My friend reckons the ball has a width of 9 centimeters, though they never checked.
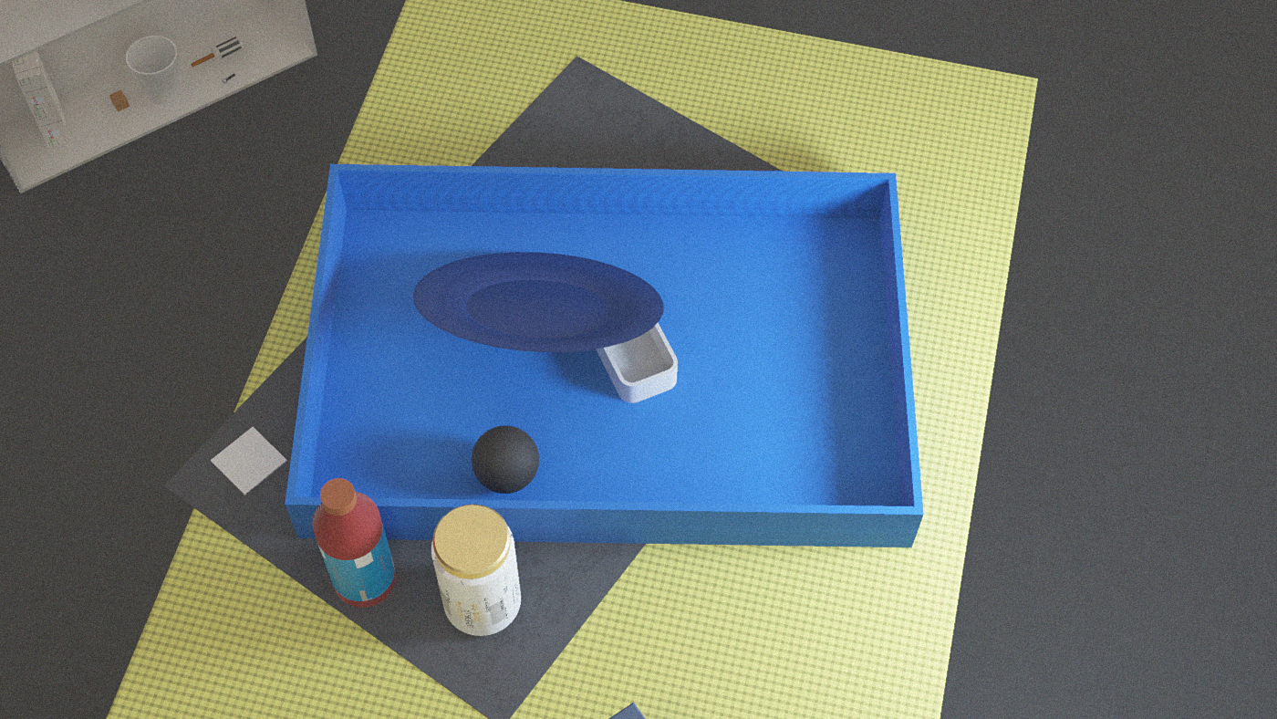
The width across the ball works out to 6 centimeters.
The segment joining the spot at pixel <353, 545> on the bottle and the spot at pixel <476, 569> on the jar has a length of 12 centimeters.
